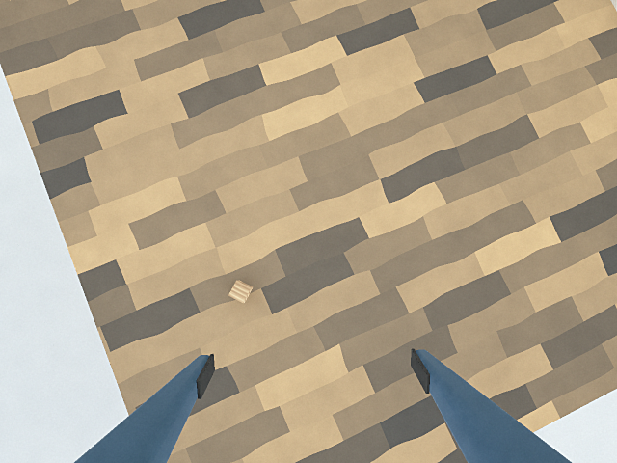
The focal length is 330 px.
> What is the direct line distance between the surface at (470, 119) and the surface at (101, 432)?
around 1426 mm
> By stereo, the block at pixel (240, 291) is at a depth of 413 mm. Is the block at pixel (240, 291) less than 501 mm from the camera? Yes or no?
yes
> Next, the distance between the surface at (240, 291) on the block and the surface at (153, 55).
around 352 mm
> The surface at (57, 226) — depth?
around 1206 mm
